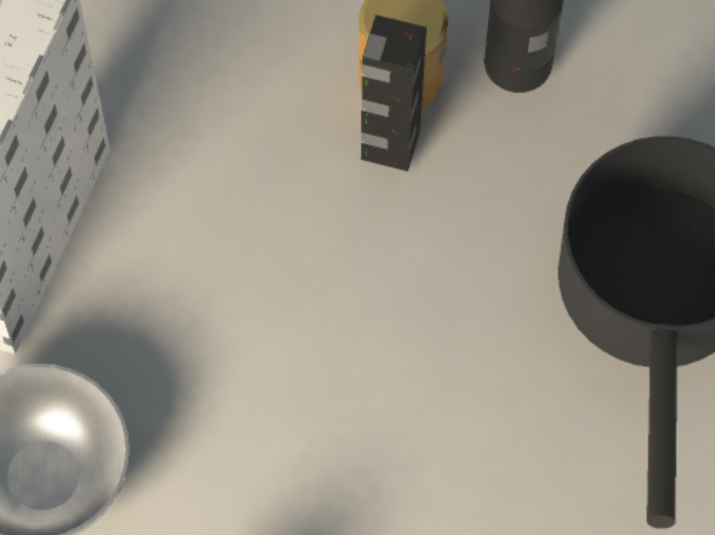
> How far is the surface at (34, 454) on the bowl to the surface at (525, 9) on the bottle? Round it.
0.5 m.
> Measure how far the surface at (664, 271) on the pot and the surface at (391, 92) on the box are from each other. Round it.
0.3 m.
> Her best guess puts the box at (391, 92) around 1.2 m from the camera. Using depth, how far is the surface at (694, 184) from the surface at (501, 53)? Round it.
0.2 m.
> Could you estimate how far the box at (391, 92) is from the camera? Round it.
2 m.
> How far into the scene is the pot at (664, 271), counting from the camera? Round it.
2.1 m.
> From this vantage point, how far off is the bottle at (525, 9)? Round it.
2 m.
